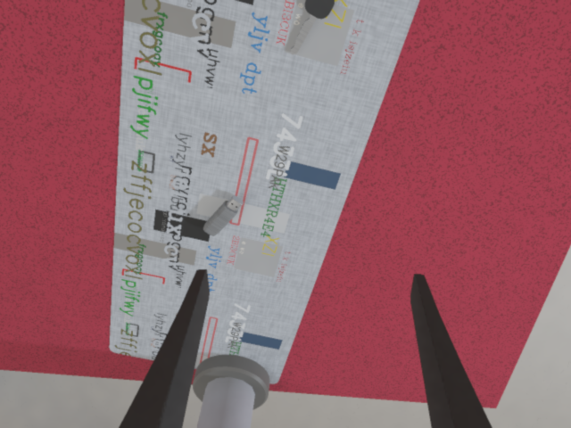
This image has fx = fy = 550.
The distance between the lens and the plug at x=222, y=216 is 49.5 centimetres.
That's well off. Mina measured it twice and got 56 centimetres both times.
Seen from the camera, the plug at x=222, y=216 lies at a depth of 56 centimetres.
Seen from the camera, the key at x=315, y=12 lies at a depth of 43.6 centimetres.
